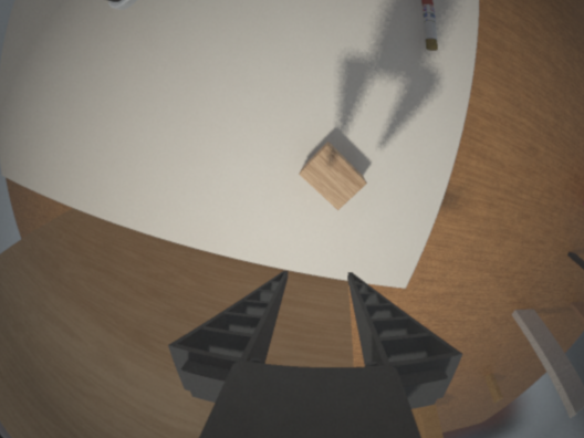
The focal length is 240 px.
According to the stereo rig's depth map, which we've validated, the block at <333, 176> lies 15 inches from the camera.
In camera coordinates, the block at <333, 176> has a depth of 15 inches.
